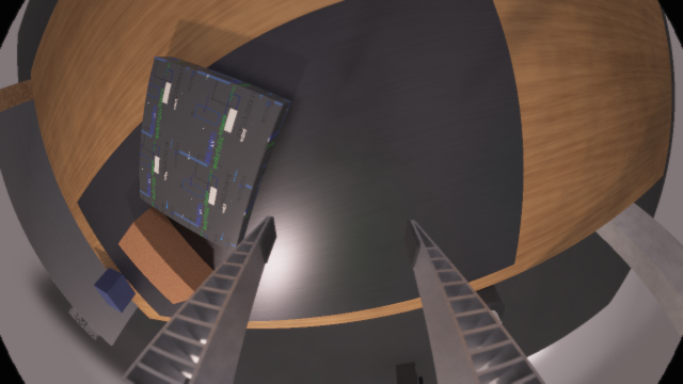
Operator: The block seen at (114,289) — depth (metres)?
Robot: 0.273 m
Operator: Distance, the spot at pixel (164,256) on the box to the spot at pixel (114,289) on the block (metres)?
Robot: 0.304 m
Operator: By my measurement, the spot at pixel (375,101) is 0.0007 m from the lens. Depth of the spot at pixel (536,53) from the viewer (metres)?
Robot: 0.124 m
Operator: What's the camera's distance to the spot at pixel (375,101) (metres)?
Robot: Roughly 0.159 m. The 0.0007 m figure must have the wrong number or unit.
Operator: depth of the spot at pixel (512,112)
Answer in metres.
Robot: 0.151 m
